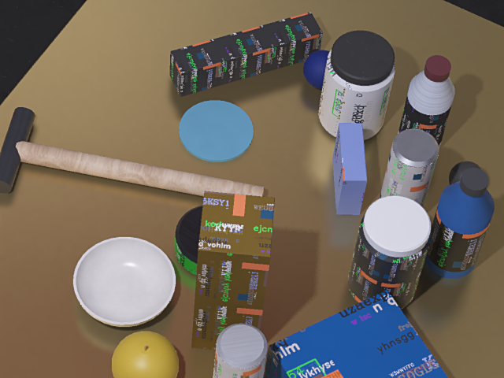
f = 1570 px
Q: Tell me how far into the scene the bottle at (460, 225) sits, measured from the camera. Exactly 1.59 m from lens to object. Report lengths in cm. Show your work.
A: Depth ≈ 159.0 cm (given)
No estimate is needed, so the answer is 159.0 cm.
